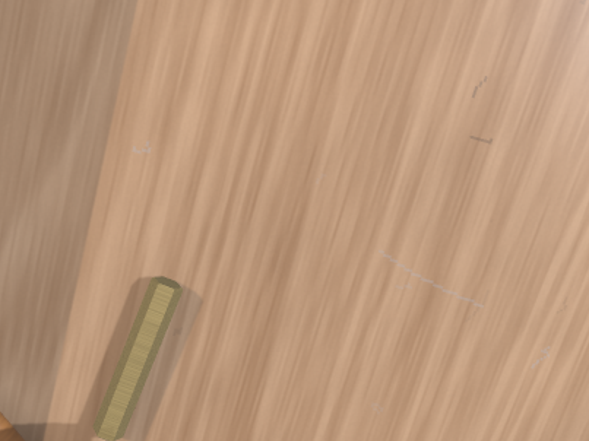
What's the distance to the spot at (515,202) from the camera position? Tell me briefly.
That's 17.8 centimetres.
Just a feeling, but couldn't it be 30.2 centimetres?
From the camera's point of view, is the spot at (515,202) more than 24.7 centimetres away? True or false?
false
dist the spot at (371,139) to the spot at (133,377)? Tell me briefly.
I'd say 8.7 centimetres.
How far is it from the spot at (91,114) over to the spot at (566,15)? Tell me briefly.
Approximately 11.8 centimetres.
